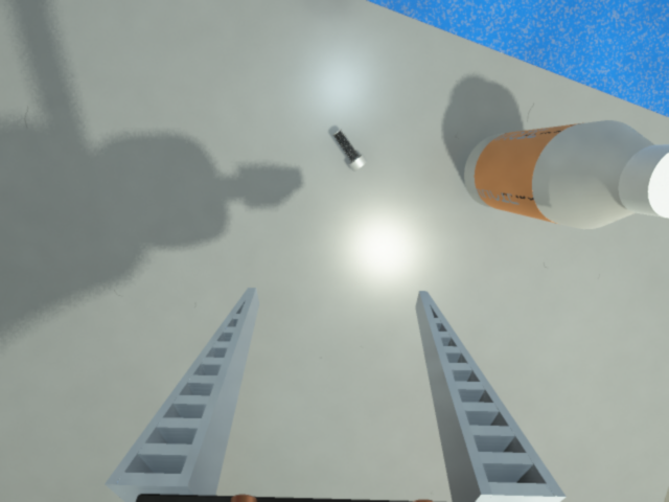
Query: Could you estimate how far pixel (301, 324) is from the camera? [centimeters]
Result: 27.2
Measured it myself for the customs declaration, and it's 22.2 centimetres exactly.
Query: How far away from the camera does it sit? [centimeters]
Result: 22.2
